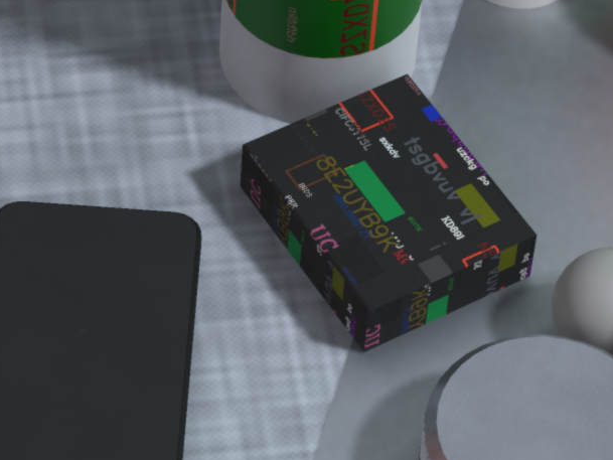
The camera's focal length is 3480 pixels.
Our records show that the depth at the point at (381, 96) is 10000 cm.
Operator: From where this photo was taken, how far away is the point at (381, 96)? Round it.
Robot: It looks closer to 130 cm, so I'd double-check that 10000 cm.
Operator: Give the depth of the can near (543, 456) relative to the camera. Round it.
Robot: approx. 119 cm
